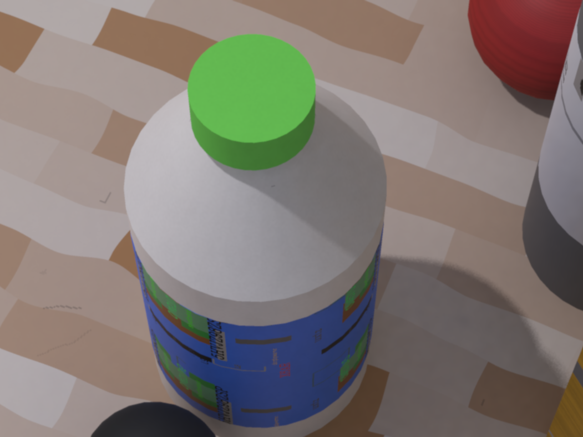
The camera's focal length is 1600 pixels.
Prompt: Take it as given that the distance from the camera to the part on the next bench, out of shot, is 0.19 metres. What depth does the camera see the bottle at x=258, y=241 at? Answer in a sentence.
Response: It's about 0.392 metres away.

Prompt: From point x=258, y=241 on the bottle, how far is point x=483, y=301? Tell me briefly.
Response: approx 0.143 metres

